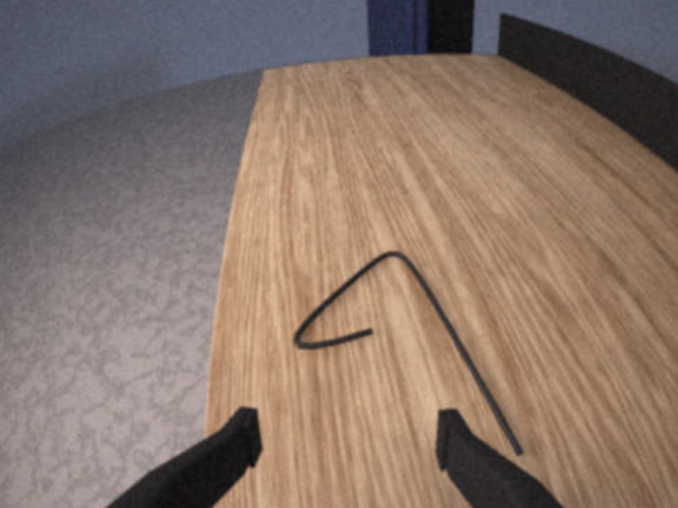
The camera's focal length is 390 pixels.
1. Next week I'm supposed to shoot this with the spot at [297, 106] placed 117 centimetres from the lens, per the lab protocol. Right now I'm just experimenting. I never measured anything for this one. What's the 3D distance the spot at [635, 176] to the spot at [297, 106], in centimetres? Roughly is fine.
74 centimetres
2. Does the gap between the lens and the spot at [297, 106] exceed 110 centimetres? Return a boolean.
false
